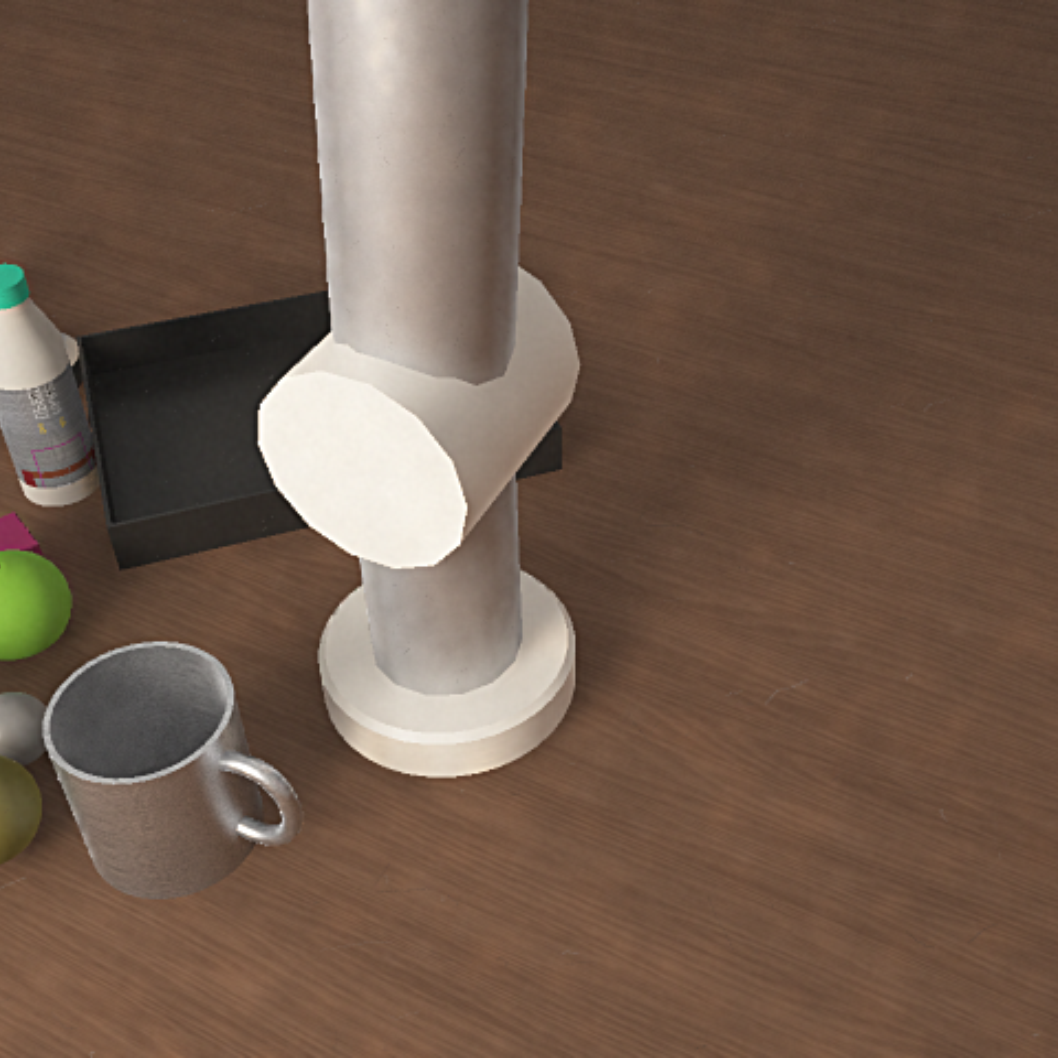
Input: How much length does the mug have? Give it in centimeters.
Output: 12.4 cm
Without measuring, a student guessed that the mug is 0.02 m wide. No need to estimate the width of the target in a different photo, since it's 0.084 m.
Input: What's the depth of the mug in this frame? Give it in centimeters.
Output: 63.5 cm
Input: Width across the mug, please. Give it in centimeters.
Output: 8.5 cm
